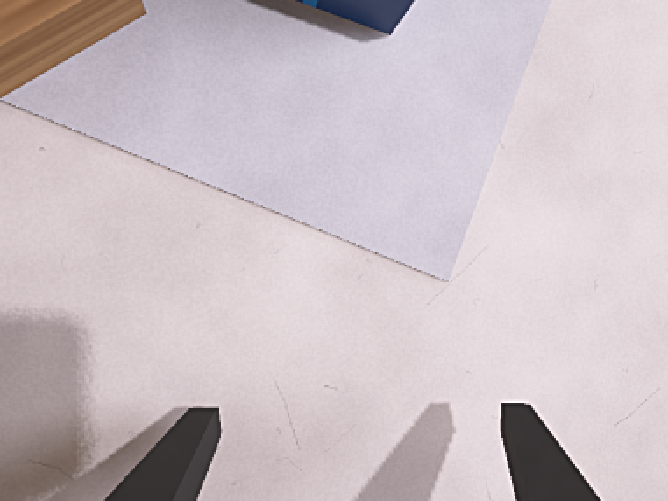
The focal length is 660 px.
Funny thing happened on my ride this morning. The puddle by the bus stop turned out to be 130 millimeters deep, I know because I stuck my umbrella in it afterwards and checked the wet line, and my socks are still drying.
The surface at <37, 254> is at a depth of 177 millimeters.
